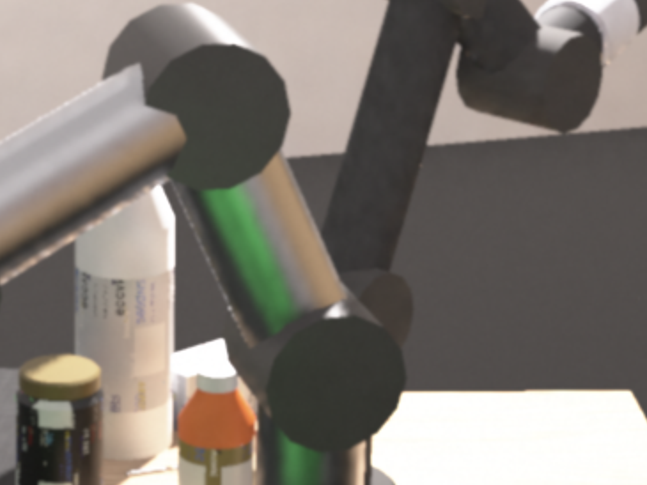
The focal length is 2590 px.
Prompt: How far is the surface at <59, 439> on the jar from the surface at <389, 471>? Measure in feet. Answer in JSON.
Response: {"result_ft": 0.9}

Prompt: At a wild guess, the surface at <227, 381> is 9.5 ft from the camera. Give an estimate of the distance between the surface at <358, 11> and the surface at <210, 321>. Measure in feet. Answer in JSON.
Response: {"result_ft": 3.4}

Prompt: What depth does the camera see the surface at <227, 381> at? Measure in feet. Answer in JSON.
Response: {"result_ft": 6.1}

